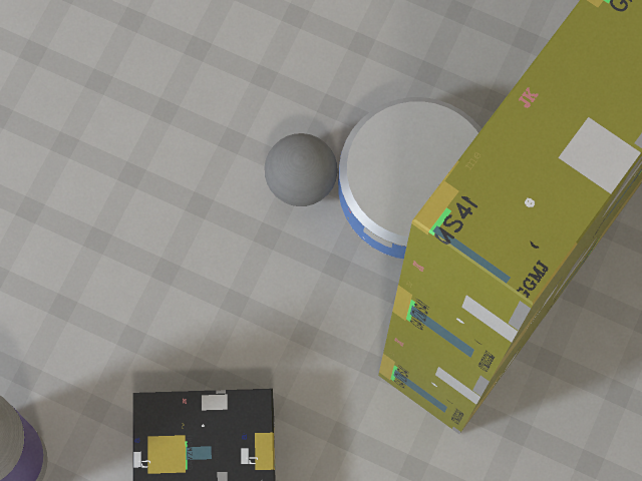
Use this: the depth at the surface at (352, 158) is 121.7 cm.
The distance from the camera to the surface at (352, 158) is 121.7 cm.
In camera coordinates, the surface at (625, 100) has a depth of 84.8 cm.
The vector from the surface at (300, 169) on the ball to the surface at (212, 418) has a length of 19.4 cm.
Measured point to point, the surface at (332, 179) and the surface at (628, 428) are 28.6 cm apart.
